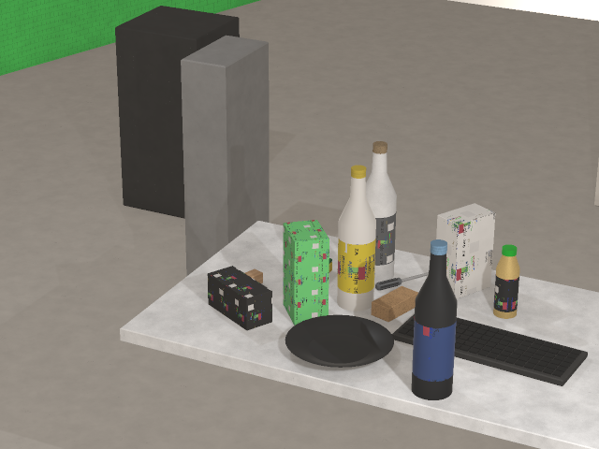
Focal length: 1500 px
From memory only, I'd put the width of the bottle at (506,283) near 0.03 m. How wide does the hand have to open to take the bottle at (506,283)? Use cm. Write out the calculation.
Distance ≈ 302.2 cm
Edge pixels: (495, 280), (518, 282)
Size in pixels = √((518 - 495)² + (282 - 280)²) = 23 px
Physical size = distance × size in pixels / focal length = 302.2 × 23 / 1500 = 4.6 cm
